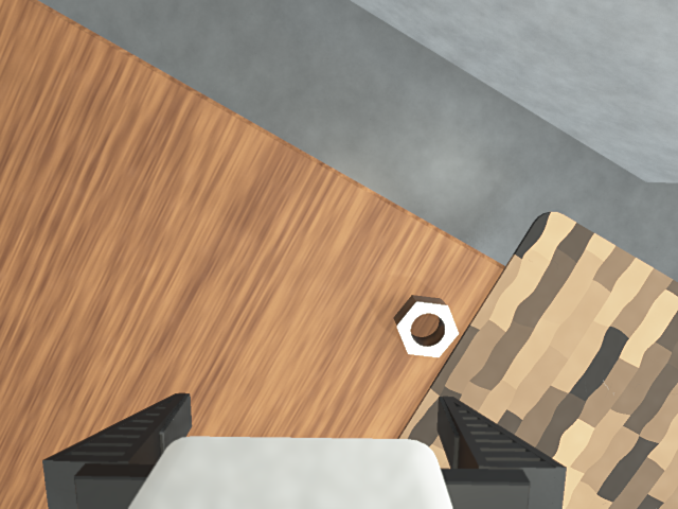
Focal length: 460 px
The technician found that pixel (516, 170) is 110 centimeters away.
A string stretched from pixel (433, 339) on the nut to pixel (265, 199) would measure 11.1 centimeters.
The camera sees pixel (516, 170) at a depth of 110 centimeters.
